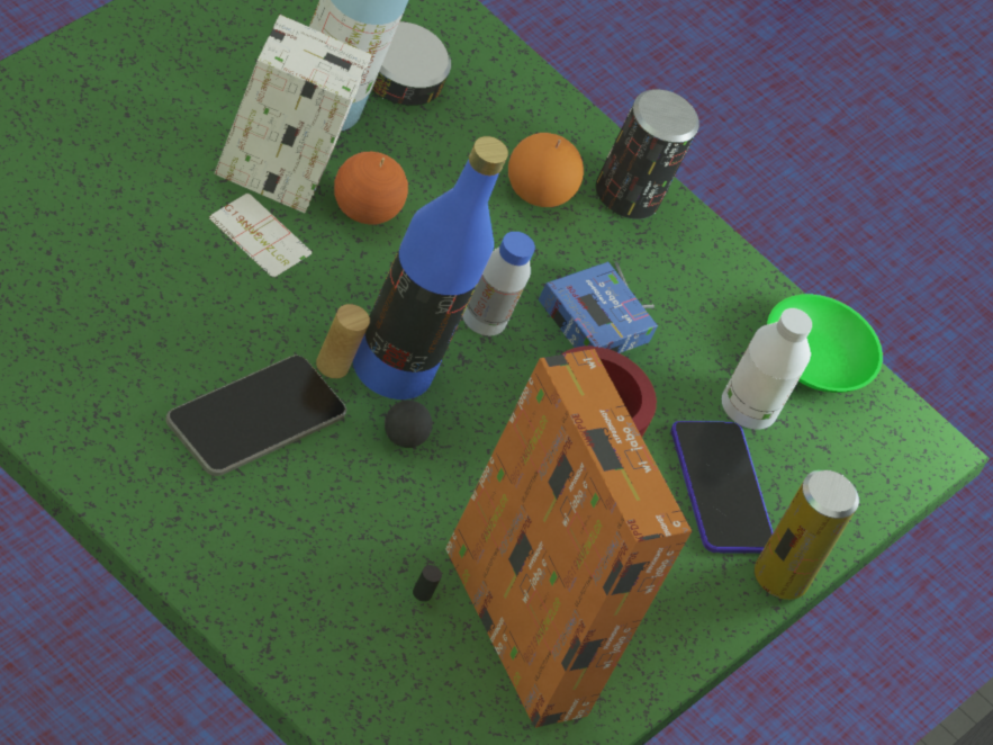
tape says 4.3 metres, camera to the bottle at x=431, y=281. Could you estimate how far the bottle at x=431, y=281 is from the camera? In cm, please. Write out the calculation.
Distance from the camera = 430.0 cm (your figure)
There's nothing to calculate: the depth is 430.0 cm.
